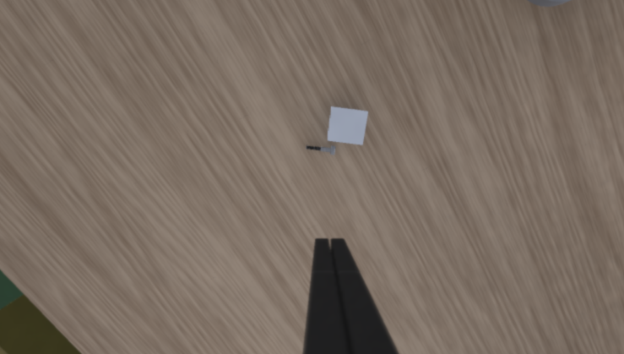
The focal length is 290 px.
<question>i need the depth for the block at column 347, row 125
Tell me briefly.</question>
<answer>33.6cm from the camera.</answer>
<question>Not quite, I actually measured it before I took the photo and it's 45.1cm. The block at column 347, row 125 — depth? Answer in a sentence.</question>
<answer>The answer is 45.1cm.</answer>
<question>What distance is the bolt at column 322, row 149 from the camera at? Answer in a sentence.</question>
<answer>It's 49.7cm away.</answer>
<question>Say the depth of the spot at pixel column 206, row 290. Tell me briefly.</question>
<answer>Depth: 59cm.</answer>
